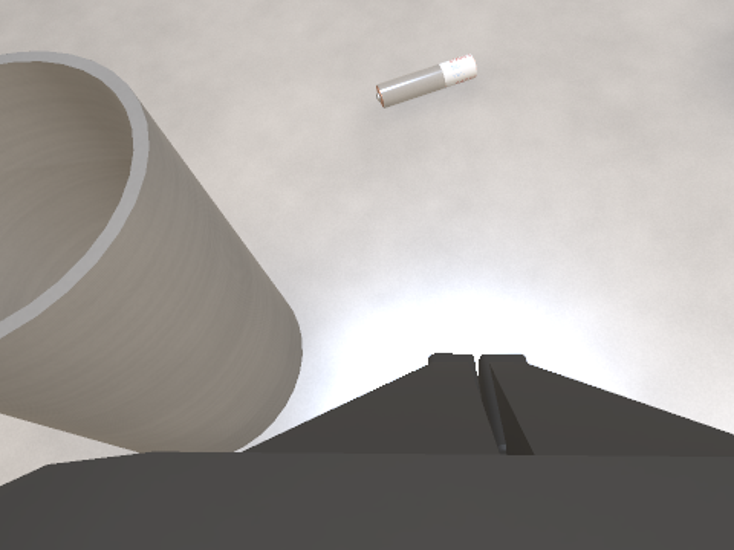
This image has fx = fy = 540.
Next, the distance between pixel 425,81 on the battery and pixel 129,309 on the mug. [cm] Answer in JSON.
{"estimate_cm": 17.2}
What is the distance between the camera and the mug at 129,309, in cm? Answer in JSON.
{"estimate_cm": 10.7}
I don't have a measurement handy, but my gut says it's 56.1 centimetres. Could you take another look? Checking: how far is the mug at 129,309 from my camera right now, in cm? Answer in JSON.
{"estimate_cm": 10.7}
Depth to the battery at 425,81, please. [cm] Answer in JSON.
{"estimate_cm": 23.5}
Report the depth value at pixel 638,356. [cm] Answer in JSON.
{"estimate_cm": 17.7}
